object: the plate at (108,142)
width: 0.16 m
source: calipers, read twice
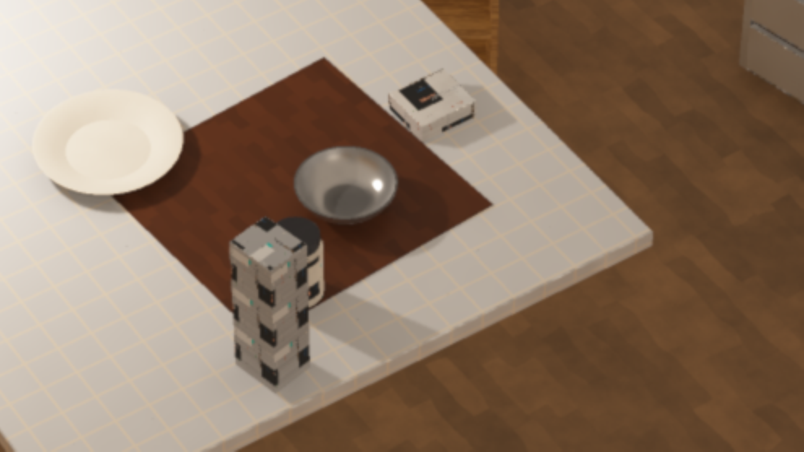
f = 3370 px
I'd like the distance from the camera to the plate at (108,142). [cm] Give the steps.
Physical size = 16.0 cm, as given
Edges: (33, 142), (181, 142)
Apparent size = 181 - 33 = 148 px
Depth = focal length * physical size / apparent size = 3370 * 16.0 / 148 = 364.3 cm
